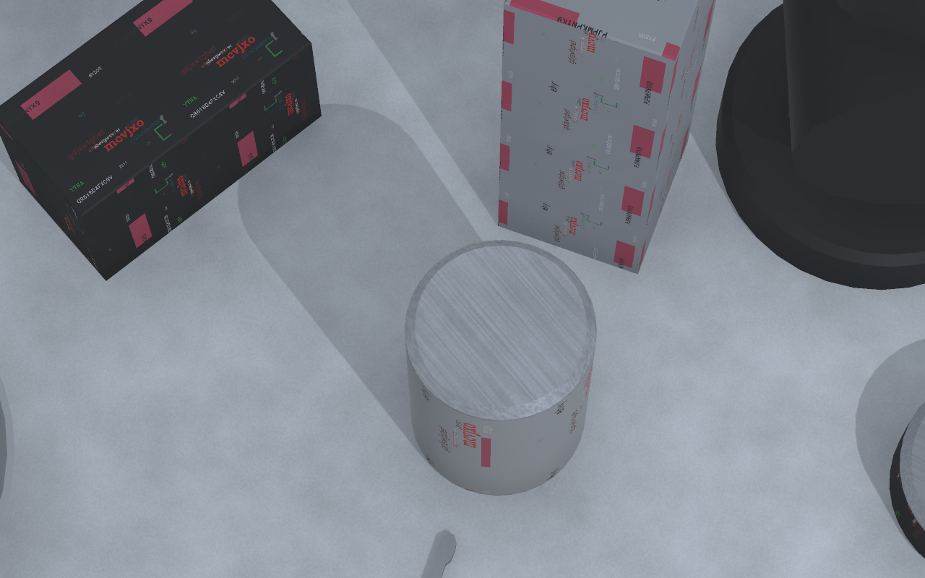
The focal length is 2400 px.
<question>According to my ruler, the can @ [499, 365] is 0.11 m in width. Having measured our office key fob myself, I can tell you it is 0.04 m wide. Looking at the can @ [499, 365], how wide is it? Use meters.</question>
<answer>0.11 m</answer>
